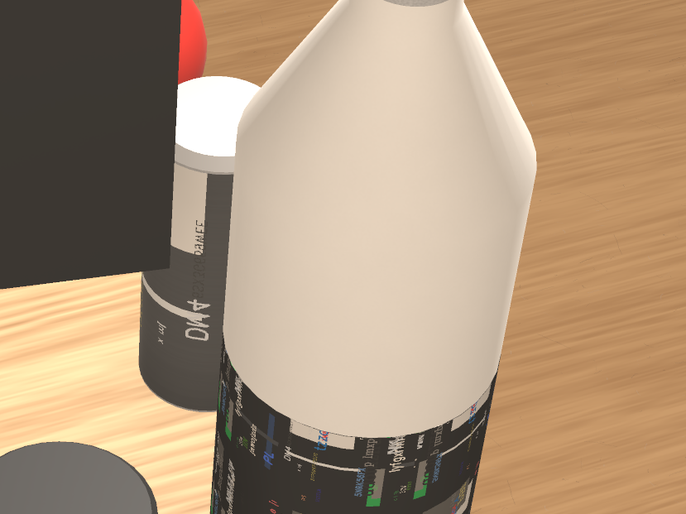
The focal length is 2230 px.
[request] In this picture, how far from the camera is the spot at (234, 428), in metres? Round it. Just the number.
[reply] 0.7
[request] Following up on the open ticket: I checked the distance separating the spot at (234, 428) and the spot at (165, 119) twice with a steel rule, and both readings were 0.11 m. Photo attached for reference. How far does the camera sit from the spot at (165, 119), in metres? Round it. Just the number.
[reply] 0.75
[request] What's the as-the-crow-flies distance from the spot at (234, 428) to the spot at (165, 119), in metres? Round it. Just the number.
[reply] 0.11
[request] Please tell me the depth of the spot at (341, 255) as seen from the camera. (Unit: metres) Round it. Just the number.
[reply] 0.63
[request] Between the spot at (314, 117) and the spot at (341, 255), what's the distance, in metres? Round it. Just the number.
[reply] 0.04
